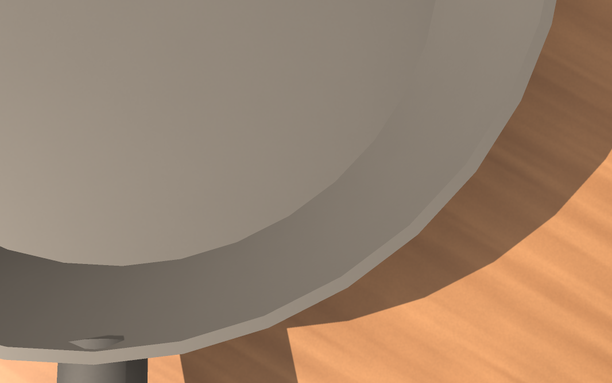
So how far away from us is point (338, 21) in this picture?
The camera is 11.8 inches from point (338, 21).
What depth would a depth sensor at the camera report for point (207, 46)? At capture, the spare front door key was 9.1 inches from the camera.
It's roughly 11.7 inches from the lens.
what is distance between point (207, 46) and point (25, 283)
Roughly 3.3 inches in a straight line.
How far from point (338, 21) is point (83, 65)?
About 2.9 inches.
